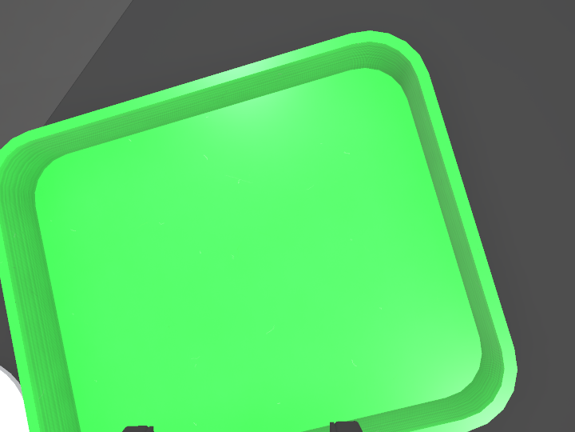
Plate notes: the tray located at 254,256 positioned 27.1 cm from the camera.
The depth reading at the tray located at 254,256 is 27.1 cm.
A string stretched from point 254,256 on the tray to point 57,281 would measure 12.4 cm.
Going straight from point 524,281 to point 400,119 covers 11.5 cm.
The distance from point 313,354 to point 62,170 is 19.2 cm.
